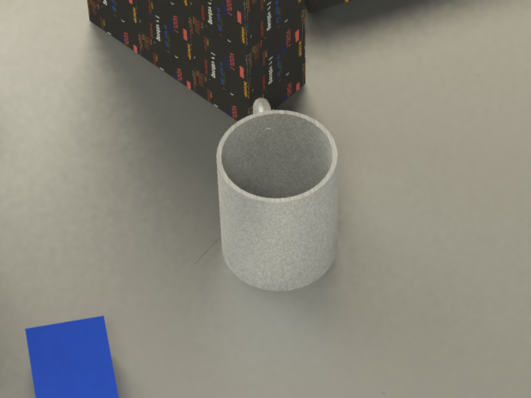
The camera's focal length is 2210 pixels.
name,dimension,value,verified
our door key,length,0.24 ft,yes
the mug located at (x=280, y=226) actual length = 0.4 ft
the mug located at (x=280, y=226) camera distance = 4.6 ft
